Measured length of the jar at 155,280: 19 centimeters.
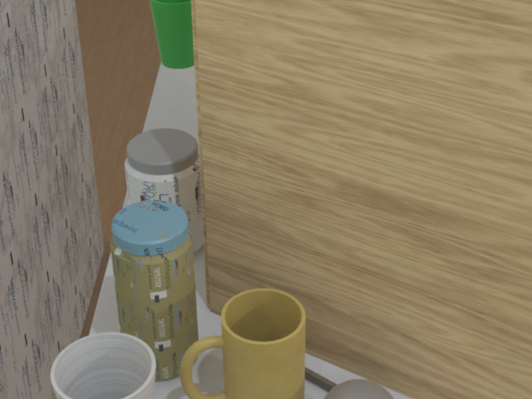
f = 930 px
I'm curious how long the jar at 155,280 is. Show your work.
Actual size = 19.0 cm, as given
So the length is 19.0 cm.
